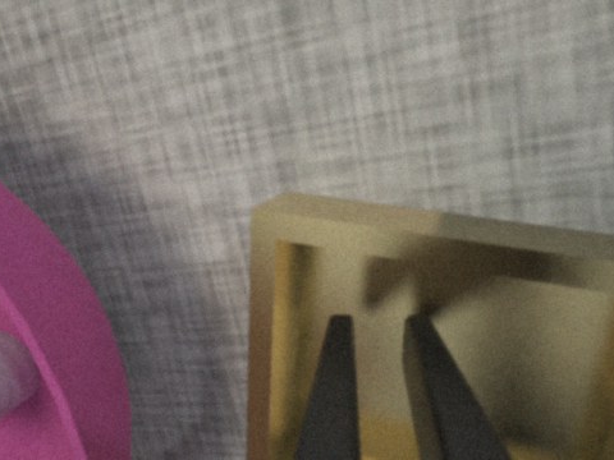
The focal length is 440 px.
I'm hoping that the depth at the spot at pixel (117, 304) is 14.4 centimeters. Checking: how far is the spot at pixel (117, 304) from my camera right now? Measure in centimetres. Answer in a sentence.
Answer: Relative to the camera, the spot at pixel (117, 304) sits at a depth of 16.3 centimeters.
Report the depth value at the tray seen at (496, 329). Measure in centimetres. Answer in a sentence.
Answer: The tray seen at (496, 329) is at a depth of 11.7 centimeters.
